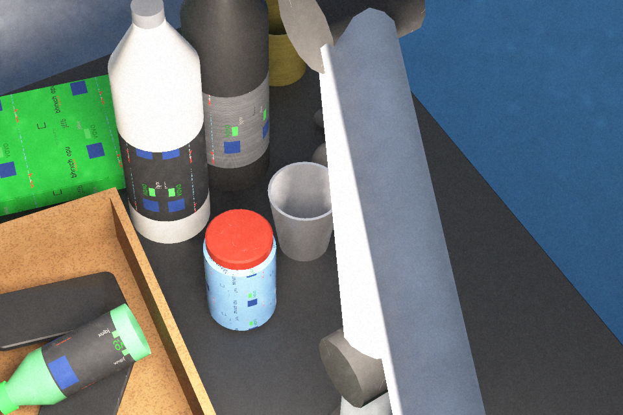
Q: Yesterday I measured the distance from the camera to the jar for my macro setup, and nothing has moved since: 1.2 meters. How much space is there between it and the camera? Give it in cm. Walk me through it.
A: Depth = 120.0 cm (your figure)
No estimate is needed, so the answer is 120.0 cm.
